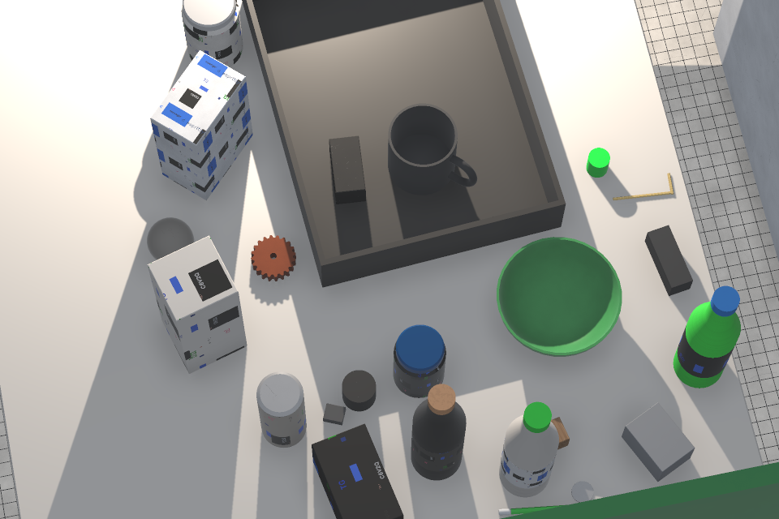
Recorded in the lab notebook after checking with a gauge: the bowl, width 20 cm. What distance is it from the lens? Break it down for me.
Real span = 20.0 cm, as given
Opposite edges: (497, 296), (621, 296)
Apparent span = 621 − 497 = 124 px
Focal length ≈ 2290 px
Distance from the camera = focal length × real span / apparent span = 2290 × 20.0 / 124 = 369.4 cm
